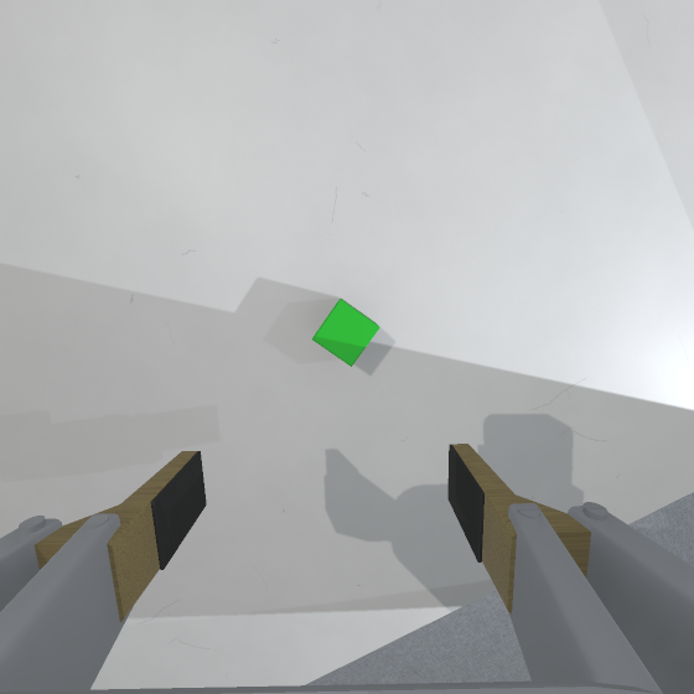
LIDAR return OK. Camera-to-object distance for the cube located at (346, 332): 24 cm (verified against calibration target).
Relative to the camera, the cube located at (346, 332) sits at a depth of 24 cm.
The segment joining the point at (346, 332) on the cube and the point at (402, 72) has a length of 19.3 cm.
